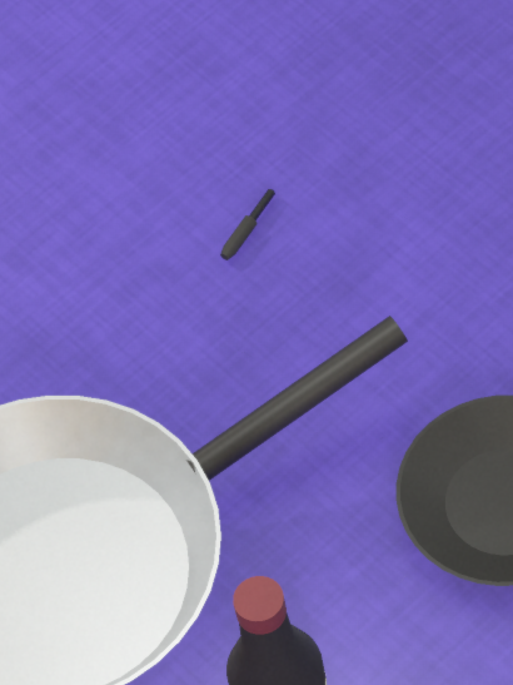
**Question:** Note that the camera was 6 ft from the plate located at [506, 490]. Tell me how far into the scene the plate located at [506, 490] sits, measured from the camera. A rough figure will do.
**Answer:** Depth: 6 ft.

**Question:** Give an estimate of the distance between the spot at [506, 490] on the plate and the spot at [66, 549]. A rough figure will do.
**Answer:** Straight line: 1 ft.

